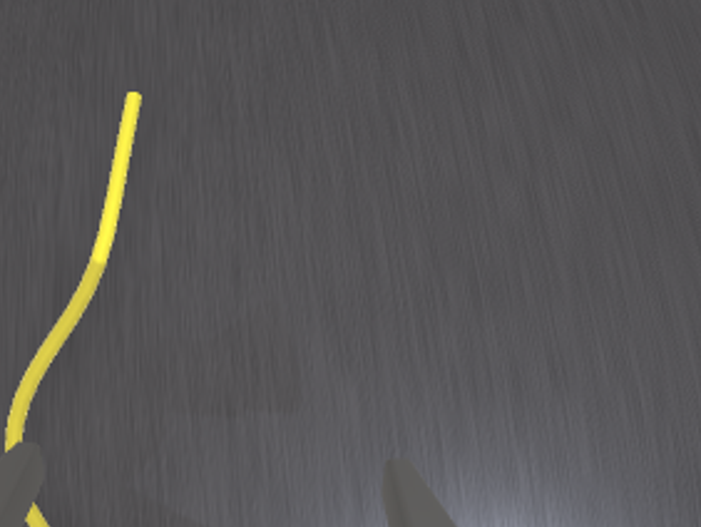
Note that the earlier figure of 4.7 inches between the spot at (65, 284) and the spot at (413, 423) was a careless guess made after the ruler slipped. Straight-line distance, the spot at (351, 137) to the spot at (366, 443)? about 5 inches
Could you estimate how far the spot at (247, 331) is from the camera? about 11.1 inches
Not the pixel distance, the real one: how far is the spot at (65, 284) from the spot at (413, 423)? about 5.9 inches
